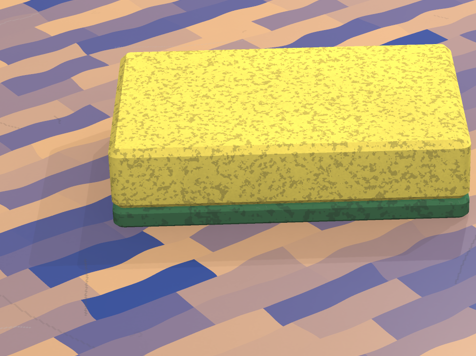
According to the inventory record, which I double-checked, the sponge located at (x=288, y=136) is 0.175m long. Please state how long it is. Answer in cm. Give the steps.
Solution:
Actual span ≈ 17.5 cm (your figure)
So the length is 17.5 cm.
